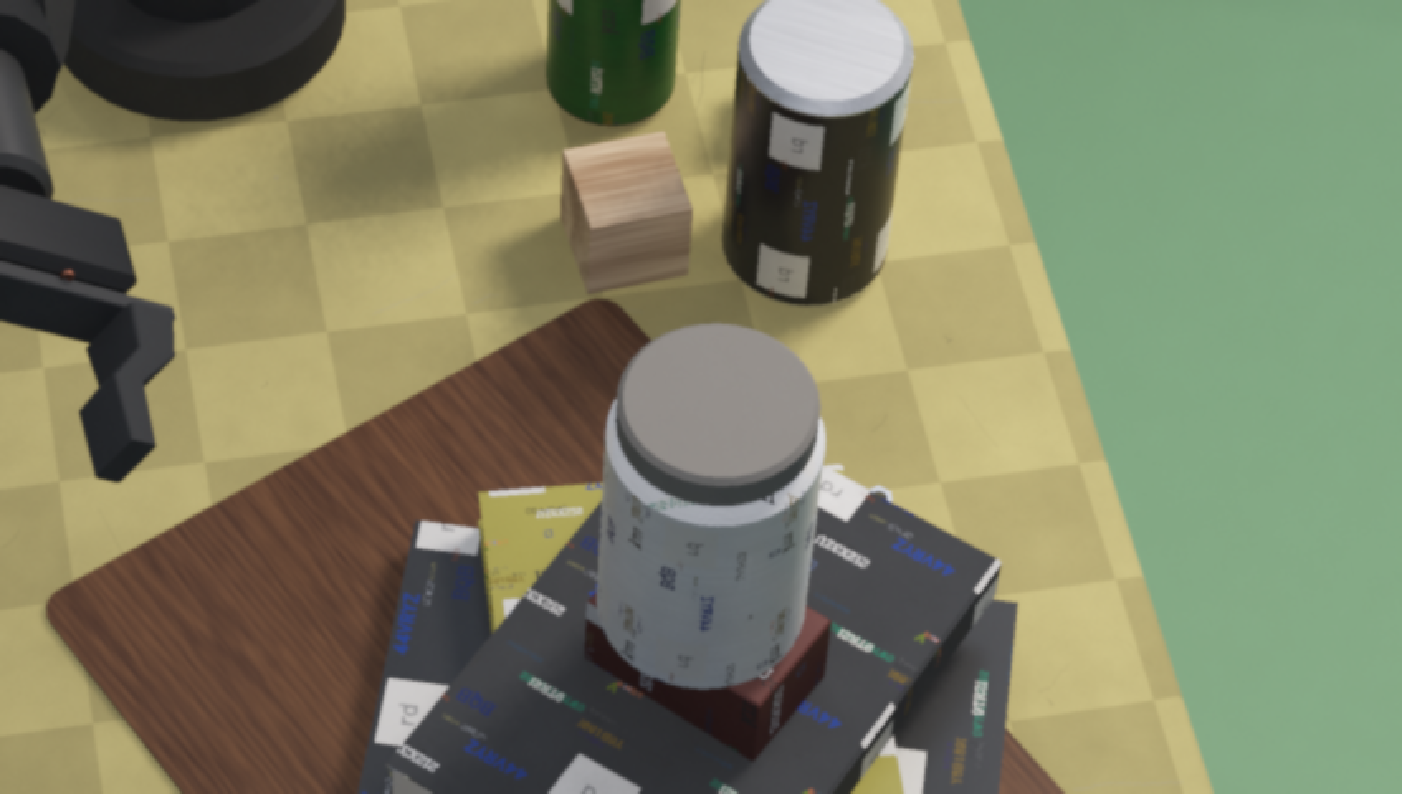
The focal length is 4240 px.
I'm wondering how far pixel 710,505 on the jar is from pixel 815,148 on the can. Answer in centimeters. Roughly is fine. 27 cm
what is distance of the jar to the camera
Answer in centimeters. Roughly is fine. 136 cm
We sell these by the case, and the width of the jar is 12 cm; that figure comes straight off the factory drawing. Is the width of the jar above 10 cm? Yes
